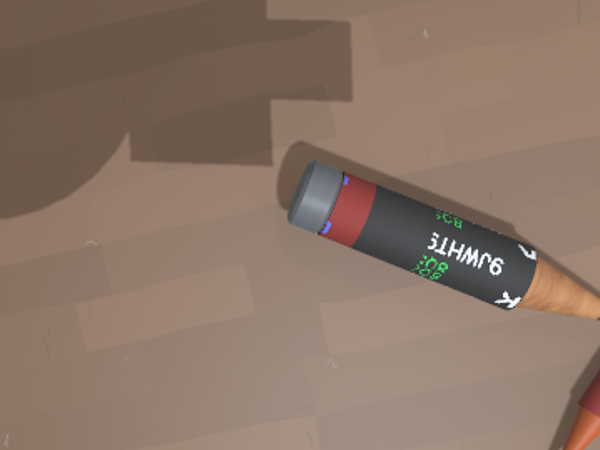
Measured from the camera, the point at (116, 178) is 20 cm away.
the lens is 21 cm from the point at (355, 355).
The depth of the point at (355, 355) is 21 cm.
